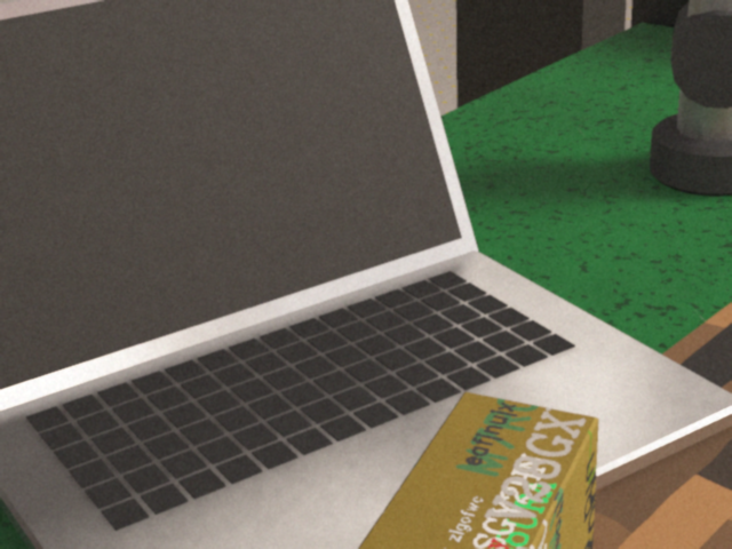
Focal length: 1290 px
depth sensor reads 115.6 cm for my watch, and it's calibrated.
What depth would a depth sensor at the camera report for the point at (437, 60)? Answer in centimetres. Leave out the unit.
342.3

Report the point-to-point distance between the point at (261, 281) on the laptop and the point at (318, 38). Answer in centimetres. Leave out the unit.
14.8

